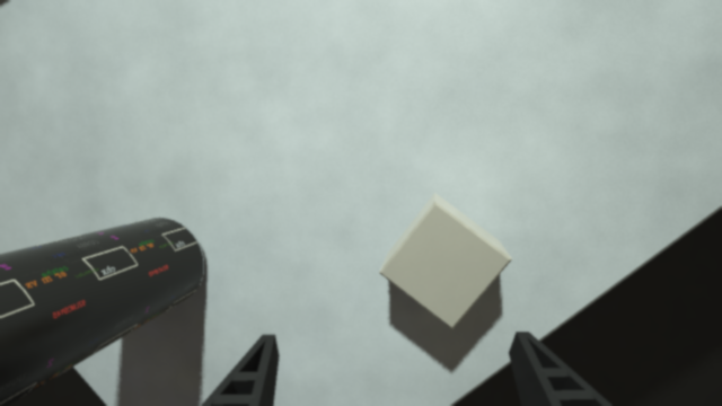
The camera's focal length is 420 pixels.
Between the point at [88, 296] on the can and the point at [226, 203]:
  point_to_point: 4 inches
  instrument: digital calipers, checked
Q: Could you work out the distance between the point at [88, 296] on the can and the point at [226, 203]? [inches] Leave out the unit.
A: 4
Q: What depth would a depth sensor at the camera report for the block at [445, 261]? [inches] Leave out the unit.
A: 8
